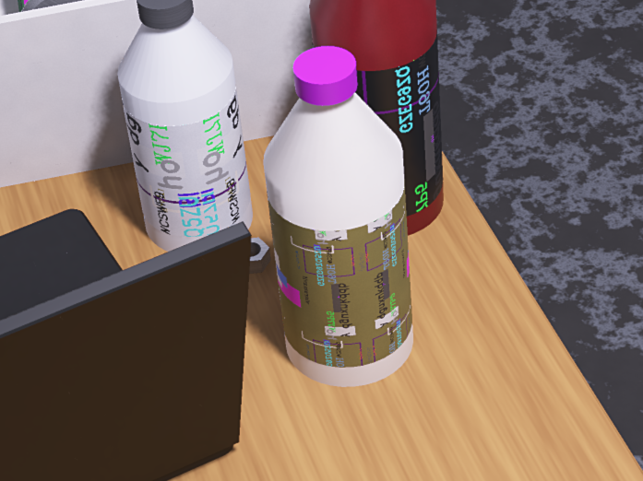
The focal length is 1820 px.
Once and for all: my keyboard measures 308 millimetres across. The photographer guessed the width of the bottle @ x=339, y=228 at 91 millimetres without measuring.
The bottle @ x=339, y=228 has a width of 68 millimetres.
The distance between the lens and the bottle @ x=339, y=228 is 892 millimetres.
